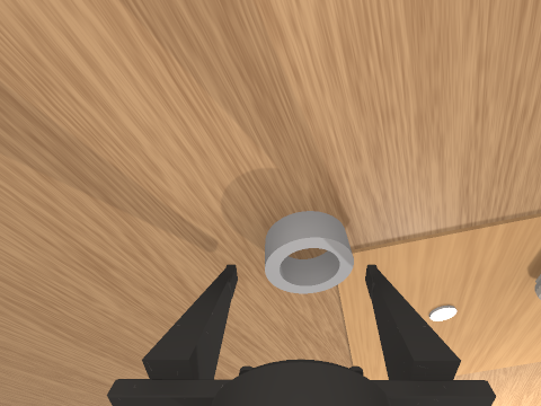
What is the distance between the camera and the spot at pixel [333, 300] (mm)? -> Somewhere near 200 mm.
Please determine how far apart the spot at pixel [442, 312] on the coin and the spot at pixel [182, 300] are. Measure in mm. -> Roughly 198 mm in a straight line.
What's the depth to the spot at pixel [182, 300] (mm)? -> I'd say 195 mm.
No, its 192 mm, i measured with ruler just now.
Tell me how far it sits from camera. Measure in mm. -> That's 192 mm.
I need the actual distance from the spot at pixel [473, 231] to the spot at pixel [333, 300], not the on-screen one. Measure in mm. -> It comes to 102 mm.
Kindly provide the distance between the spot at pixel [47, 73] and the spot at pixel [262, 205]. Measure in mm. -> I get 92 mm.
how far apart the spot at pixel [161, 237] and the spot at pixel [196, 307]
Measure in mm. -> I get 48 mm.
